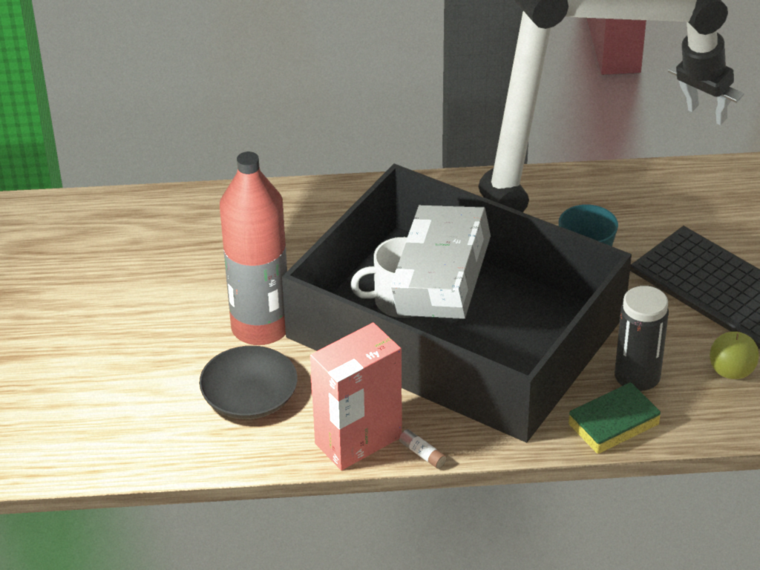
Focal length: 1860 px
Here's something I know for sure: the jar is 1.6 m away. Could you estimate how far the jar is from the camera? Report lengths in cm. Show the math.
Distance from the camera = 160.0 cm (given)
Answer: 160.0 cm
